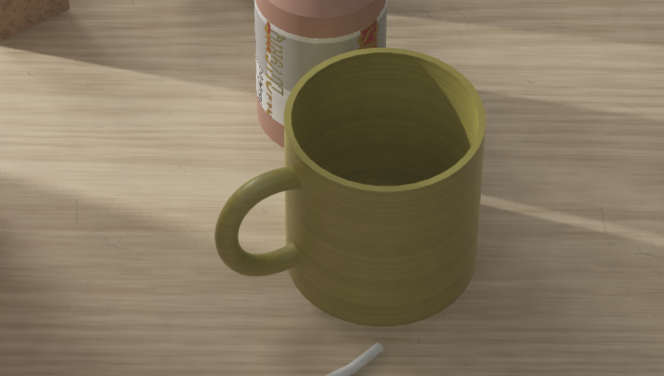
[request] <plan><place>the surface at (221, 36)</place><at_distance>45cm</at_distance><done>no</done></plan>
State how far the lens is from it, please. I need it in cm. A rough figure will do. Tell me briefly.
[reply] Close to 119cm.
